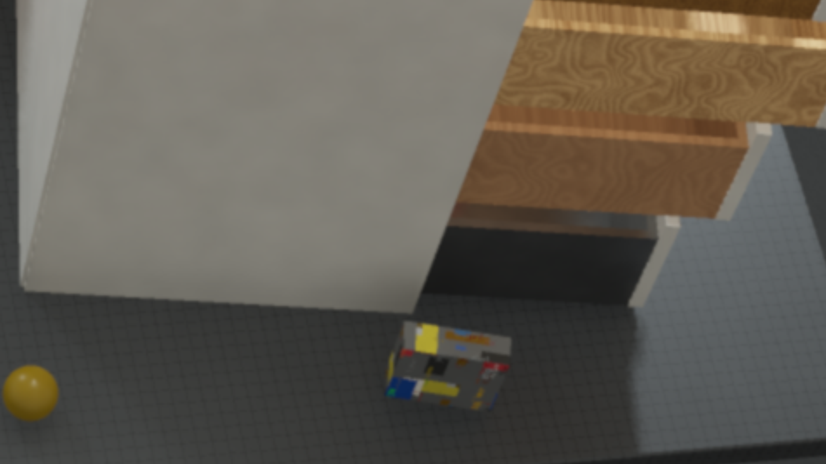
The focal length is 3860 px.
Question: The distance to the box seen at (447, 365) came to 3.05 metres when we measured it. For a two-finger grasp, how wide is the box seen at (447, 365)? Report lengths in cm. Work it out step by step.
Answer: Depth ≈ 305.0 cm (from the question)
Edges: (390, 357), (505, 375)
Apparent span = sqrt((505 - 390)^2 + (375 - 357)^2) = 116 px
True span = depth * apparent span / focal length = 305.0 * 116 / 3860 = 9.2 cm
